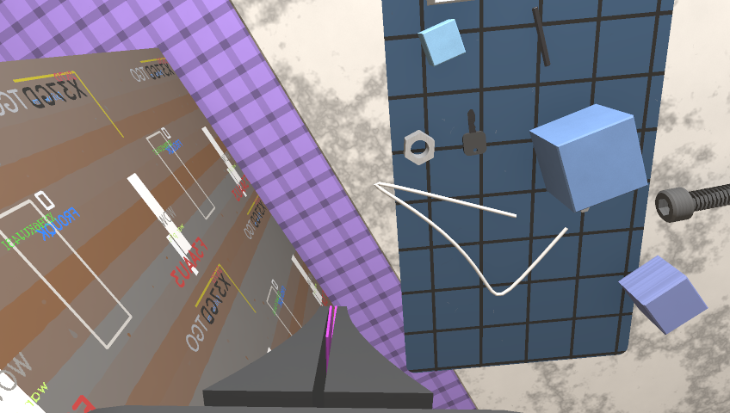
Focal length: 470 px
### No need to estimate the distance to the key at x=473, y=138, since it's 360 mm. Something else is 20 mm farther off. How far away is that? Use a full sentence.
Going by the figure you gave, it's 380 mm.

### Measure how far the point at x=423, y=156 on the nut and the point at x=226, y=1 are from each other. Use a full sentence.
The segment joining the point at x=423, y=156 on the nut and the point at x=226, y=1 has a length of 630 mm.

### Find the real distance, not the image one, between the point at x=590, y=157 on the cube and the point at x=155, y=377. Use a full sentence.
In the real scene, the point at x=590, y=157 on the cube and the point at x=155, y=377 are separated by 423 mm, point to point.

